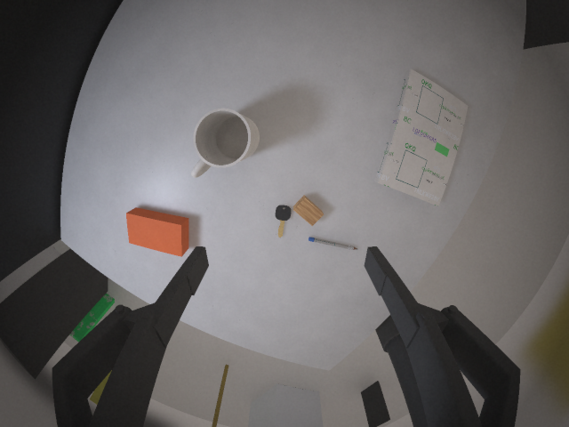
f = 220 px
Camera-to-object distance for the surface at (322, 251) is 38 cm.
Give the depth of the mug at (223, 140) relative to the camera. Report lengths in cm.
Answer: About 31.5 cm.
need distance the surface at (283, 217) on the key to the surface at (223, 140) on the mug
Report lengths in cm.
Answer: About 15.3 cm.
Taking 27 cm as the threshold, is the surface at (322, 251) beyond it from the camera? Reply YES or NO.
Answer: YES.
